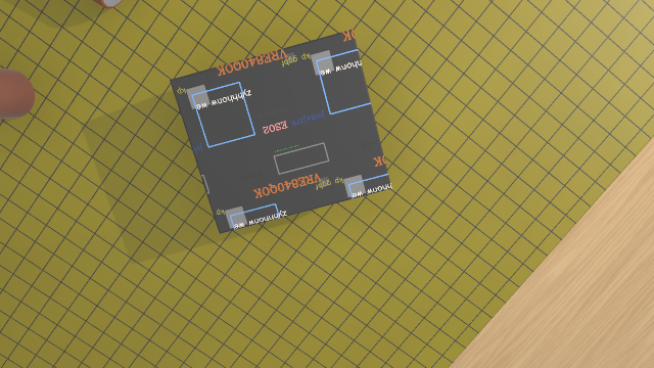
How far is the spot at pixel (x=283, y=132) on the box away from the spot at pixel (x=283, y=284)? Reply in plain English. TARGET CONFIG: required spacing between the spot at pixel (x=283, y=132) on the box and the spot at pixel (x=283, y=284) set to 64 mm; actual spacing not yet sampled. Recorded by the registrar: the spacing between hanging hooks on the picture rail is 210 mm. Around 100 mm.
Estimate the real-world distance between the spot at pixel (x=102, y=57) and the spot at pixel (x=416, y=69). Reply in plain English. About 168 mm.
